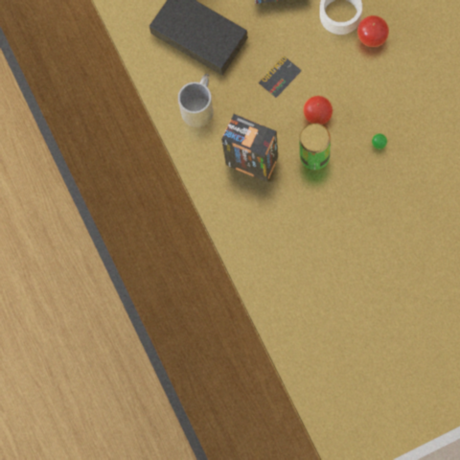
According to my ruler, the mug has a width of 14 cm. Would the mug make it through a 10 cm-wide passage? No.
